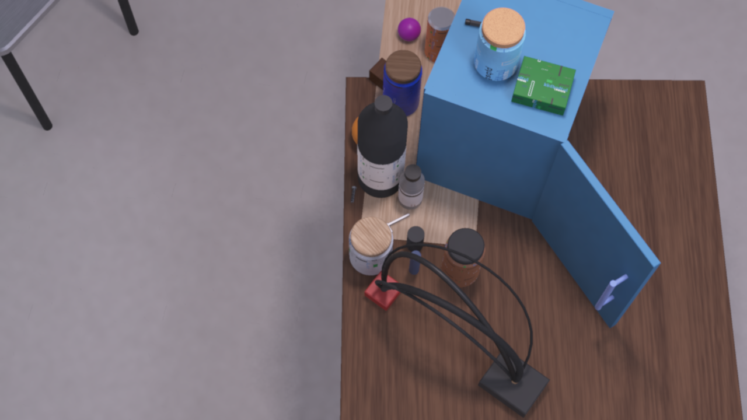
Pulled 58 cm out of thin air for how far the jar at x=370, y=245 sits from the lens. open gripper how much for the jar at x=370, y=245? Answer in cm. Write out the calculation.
Distance ≈ 205.3 cm
Edges: (349, 245), (392, 245)
Size in pixels = 392 − 349 = 43 px
Focal length ≈ 1160 px
Physical size = distance × size in pixels / focal length = 205.3 × 43 / 1160 = 7.6 cm
